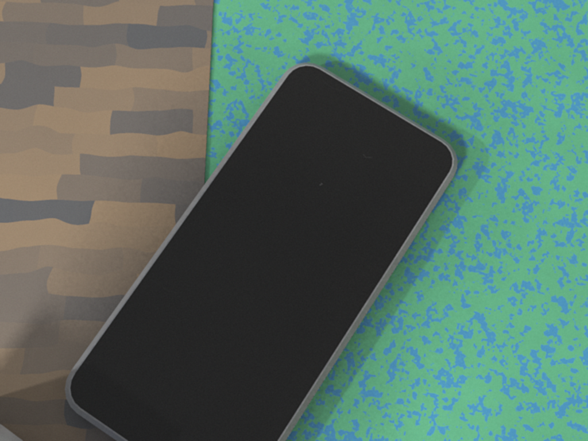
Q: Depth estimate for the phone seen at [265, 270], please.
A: Somewhere near 301 millimeters.
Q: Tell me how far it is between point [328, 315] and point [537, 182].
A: Around 88 millimeters, point to point.
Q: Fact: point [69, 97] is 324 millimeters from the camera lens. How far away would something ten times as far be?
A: It works out to 3240 millimeters.
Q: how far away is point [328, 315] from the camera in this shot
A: It's 295 millimeters away.
